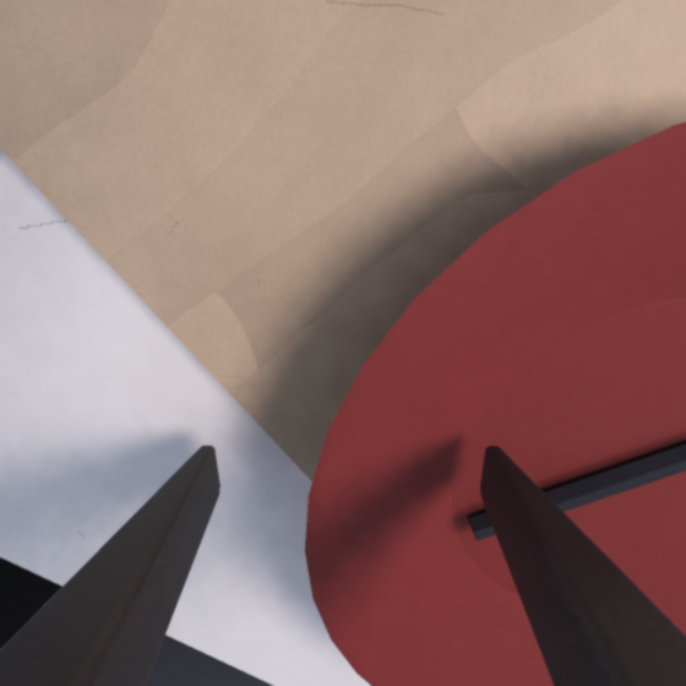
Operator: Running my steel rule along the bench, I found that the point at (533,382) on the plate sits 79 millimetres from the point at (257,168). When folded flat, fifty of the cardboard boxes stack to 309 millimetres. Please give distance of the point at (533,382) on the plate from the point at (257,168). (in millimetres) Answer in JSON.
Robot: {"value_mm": 79}
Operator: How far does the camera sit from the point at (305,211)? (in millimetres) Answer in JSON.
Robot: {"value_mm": 90}
